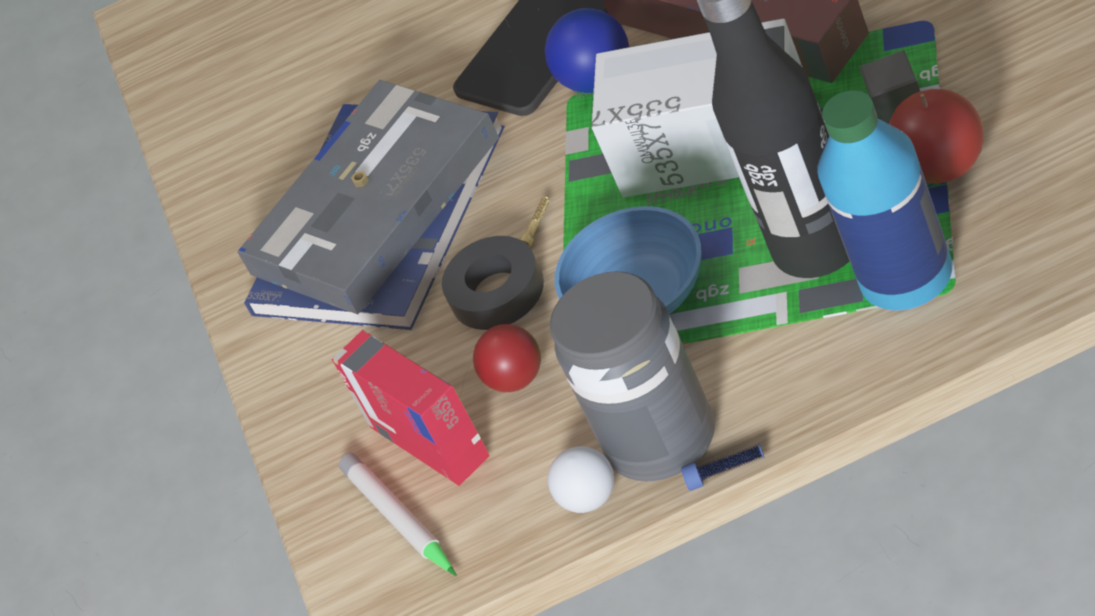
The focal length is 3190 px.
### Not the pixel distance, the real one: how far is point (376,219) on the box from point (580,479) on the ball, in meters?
0.28 m.

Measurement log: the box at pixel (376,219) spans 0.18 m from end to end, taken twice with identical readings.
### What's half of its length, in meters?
0.09 m.

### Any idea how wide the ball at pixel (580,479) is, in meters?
0.04 m.

